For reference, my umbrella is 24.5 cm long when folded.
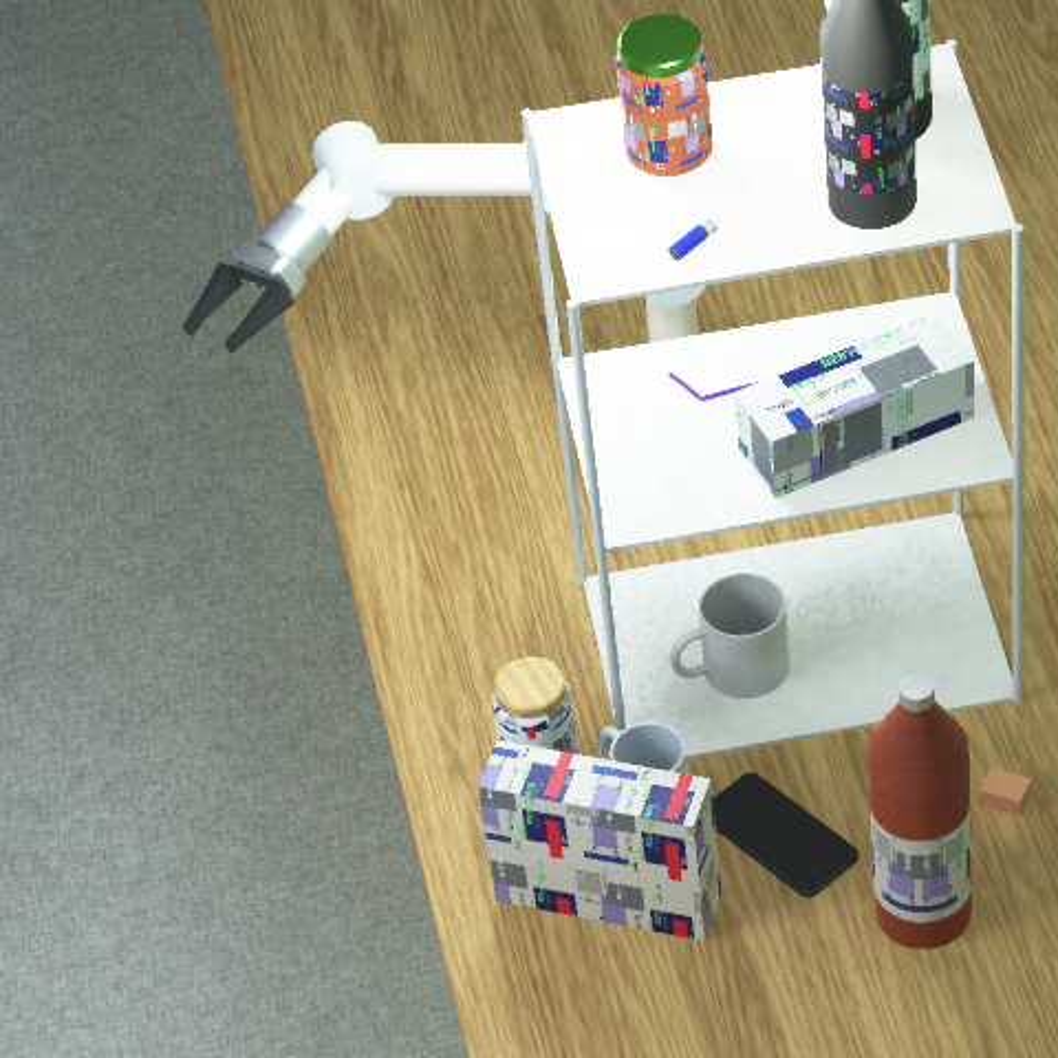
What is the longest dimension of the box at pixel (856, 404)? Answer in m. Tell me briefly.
My estimate is 0.22 metres.
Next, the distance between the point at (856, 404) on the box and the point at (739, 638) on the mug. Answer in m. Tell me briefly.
It comes to 0.31 metres.
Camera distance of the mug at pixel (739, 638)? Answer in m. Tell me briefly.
That's 3.7 metres.
